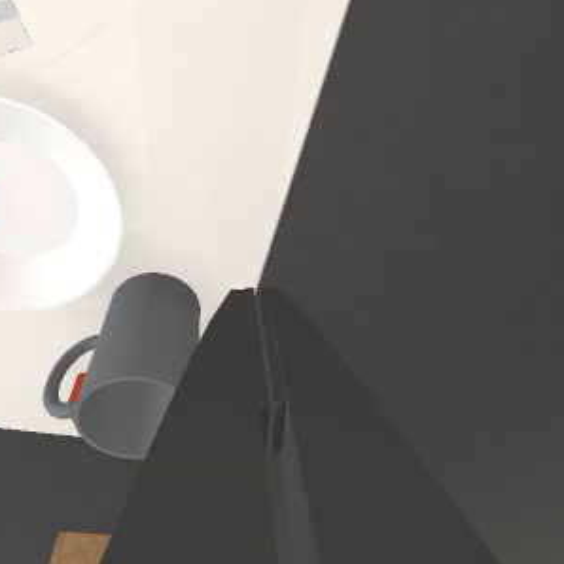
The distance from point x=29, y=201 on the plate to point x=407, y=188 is 98.4 centimetres.
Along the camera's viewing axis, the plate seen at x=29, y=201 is 26.7 centimetres out.
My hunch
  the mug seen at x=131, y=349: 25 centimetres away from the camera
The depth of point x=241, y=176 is 28.5 centimetres.
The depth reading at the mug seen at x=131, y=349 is 25.8 centimetres.
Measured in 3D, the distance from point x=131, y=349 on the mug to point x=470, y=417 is 166.9 centimetres.
